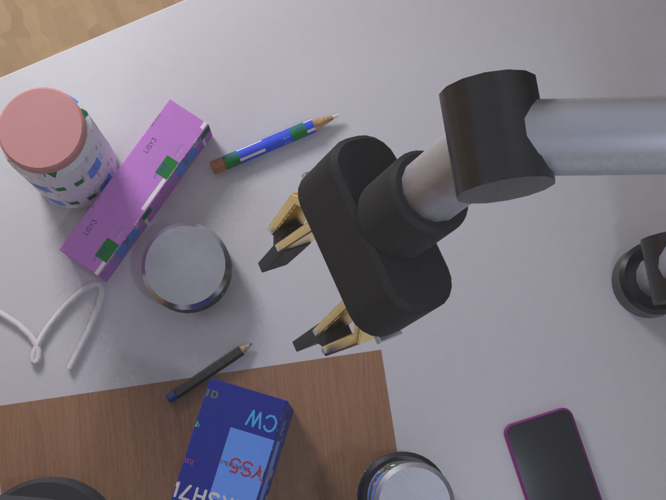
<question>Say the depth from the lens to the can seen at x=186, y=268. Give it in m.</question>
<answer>about 1.007 m</answer>
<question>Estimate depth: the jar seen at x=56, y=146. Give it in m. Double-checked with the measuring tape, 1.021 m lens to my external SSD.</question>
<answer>about 0.919 m</answer>
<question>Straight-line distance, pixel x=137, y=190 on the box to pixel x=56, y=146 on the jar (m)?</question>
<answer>about 0.115 m</answer>
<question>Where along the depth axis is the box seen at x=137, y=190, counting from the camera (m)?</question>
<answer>about 1.016 m</answer>
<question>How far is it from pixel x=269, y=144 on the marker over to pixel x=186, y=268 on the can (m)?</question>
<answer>about 0.152 m</answer>
